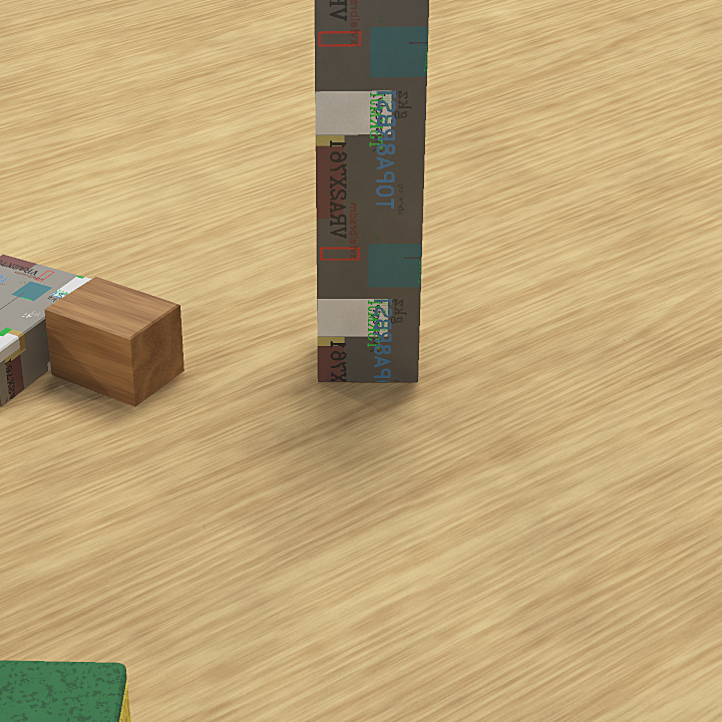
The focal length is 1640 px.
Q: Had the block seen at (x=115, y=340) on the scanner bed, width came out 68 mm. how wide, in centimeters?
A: 6.8 centimetres
